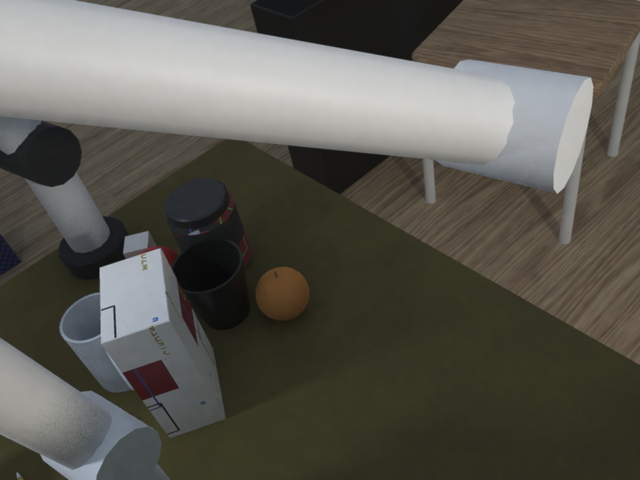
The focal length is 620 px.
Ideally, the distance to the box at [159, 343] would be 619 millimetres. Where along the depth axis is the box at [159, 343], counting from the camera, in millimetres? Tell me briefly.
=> Looks like 542 millimetres.
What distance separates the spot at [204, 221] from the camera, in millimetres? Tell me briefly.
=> Somewhere near 712 millimetres.
